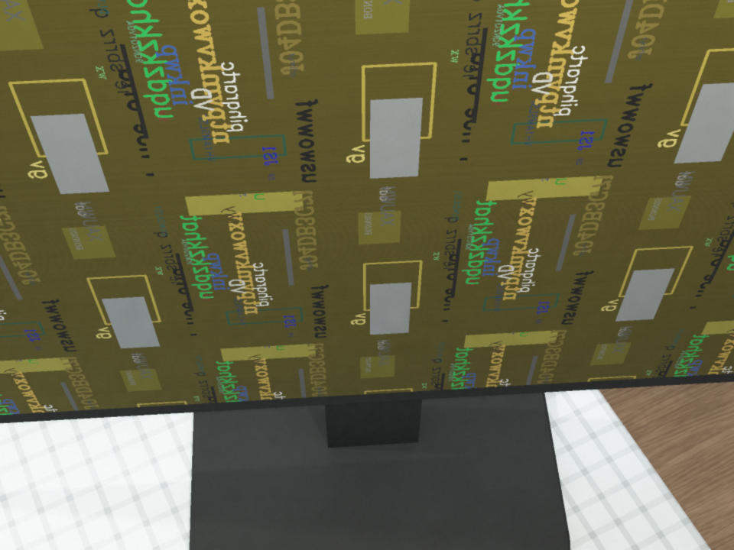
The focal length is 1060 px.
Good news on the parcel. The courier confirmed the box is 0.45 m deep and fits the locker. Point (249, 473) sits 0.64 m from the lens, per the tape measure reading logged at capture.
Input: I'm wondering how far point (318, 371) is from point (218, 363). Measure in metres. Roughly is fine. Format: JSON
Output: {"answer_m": 0.05}
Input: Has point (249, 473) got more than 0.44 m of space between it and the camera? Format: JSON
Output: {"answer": true}
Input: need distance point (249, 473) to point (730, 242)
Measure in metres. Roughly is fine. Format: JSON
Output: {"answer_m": 0.32}
